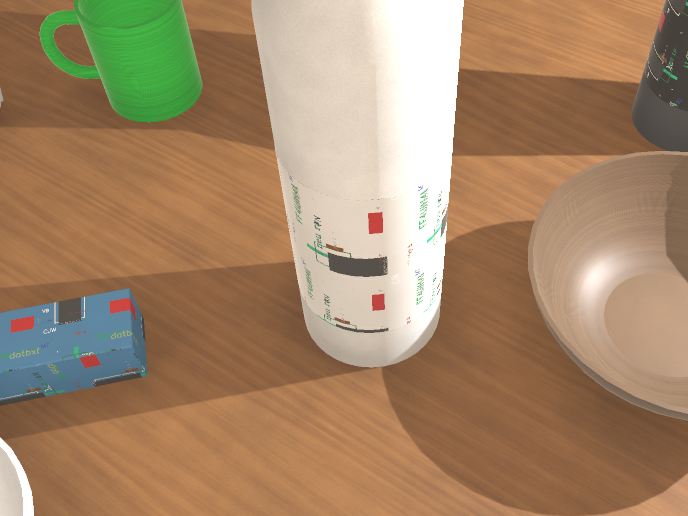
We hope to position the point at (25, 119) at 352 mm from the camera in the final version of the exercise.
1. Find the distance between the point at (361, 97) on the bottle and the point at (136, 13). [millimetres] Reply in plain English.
~383 mm
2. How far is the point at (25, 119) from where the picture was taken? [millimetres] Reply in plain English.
Depth: 648 mm.
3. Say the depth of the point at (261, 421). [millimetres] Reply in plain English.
I'd say 478 mm.
